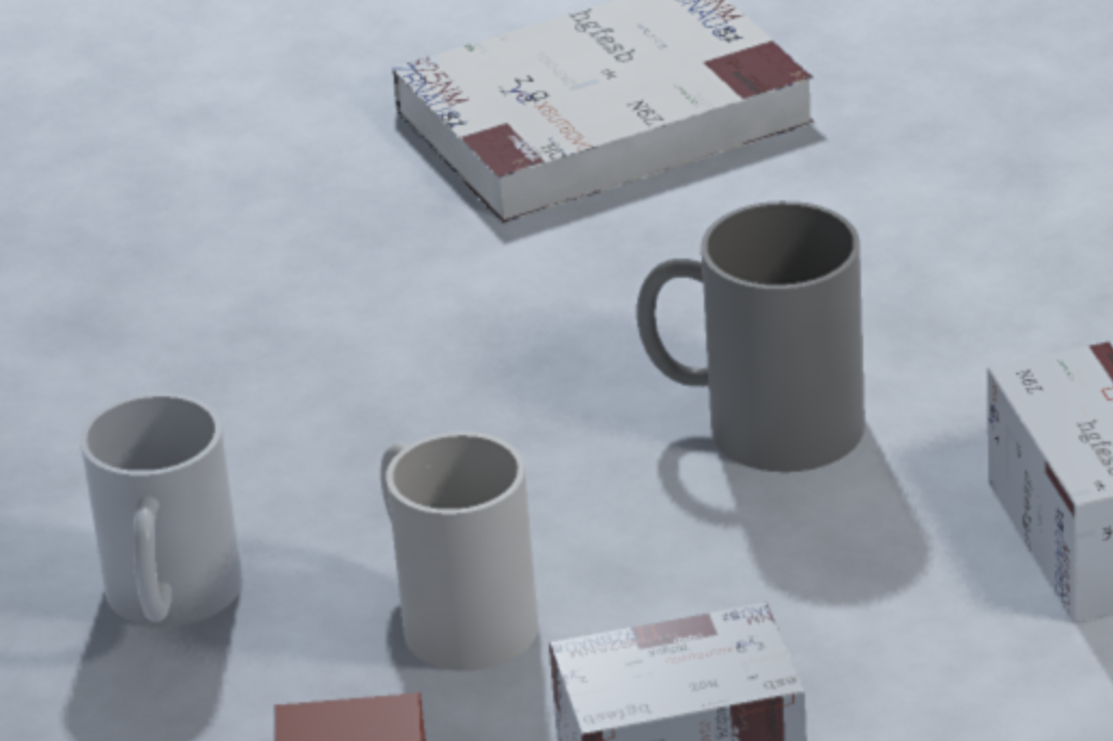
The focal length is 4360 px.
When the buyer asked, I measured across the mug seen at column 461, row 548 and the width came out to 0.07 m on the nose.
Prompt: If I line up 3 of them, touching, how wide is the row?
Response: 0.21 m.

